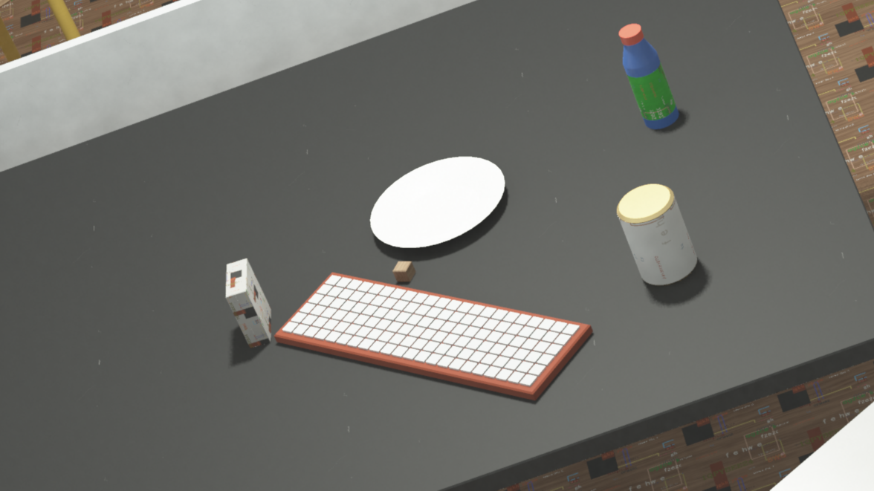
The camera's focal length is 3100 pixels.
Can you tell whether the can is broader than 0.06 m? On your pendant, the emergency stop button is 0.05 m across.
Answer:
Yes.
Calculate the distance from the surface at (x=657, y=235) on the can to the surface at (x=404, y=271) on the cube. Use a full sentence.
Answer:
The distance from the surface at (x=657, y=235) on the can to the surface at (x=404, y=271) on the cube is 0.39 m.
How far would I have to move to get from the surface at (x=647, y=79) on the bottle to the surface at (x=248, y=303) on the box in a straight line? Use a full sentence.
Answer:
Taking depth into account, the surface at (x=647, y=79) on the bottle and the surface at (x=248, y=303) on the box are 0.6 m apart.
